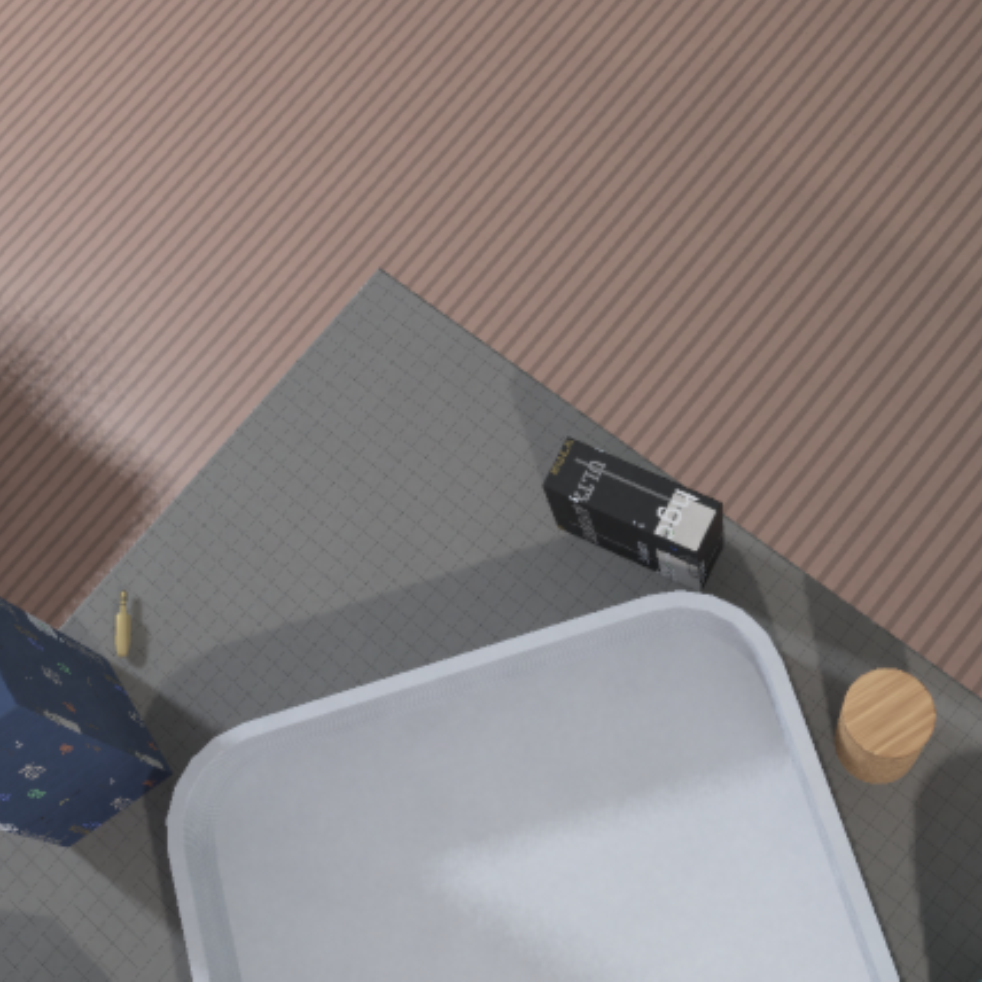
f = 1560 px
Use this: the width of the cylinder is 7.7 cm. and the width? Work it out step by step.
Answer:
True size ≈ 7.7 cm (as stated)
There's nothing to calculate: the width is 7.7 cm.
